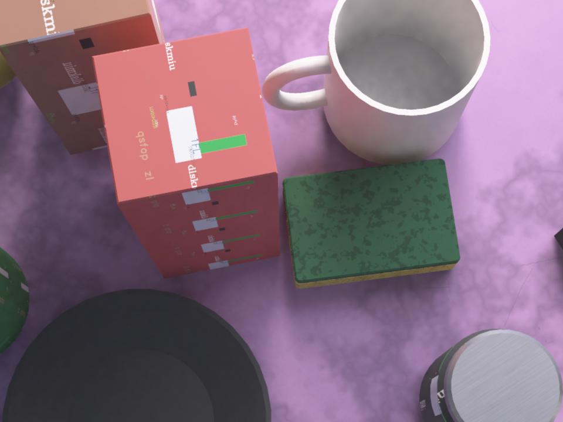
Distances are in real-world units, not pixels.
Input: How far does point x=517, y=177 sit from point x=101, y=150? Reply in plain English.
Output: Straight-line distance, point x=101, y=150 to point x=517, y=177: 24.8 cm.
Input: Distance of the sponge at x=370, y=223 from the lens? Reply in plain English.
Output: The sponge at x=370, y=223 has a depth from the camera of 68.9 cm.
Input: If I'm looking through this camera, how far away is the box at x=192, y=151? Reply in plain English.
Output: Relative to the camera, the box at x=192, y=151 sits at a depth of 51.7 cm.
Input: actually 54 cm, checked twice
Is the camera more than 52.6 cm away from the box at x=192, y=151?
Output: Yes
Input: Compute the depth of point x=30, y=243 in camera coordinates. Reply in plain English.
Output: The z-distance from the camera to point x=30, y=243 is 74.8 cm.
